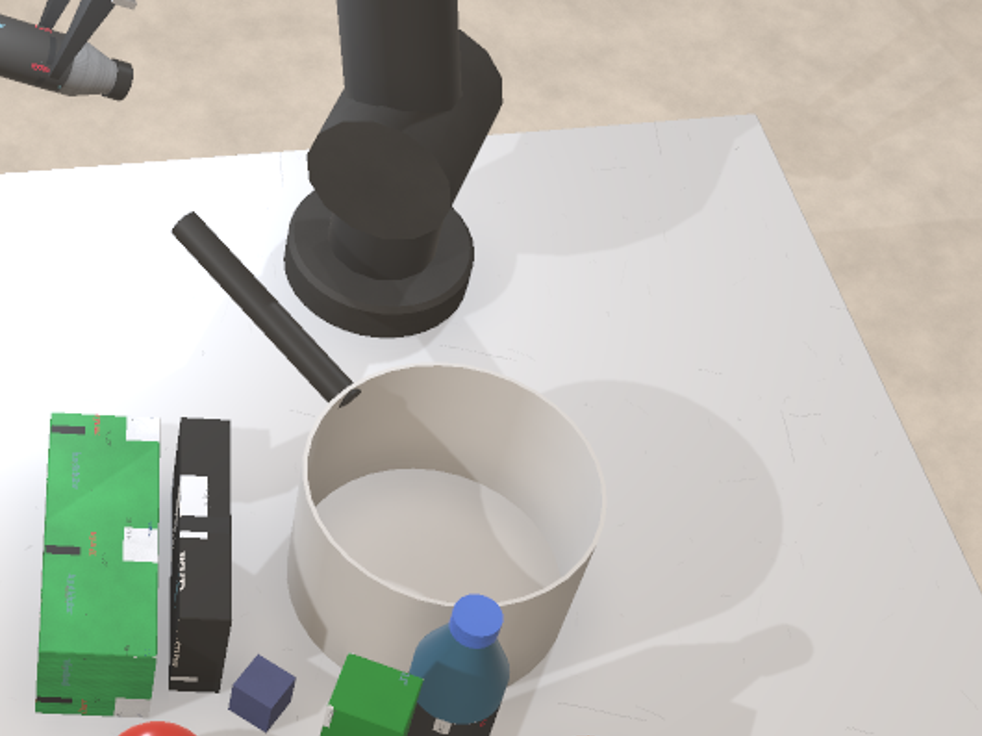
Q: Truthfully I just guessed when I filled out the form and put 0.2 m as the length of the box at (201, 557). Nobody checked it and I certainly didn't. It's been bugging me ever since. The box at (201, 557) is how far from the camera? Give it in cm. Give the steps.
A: Real size ≈ 18.1 cm
Edge pixels: (200, 419), (200, 690)
Apparent size = 690 - 419 = 271 px
Focal length ≈ 2400 px
Distance = focal length * real size / apparent size = 2400 * 18.1 / 271 = 160.3 cm
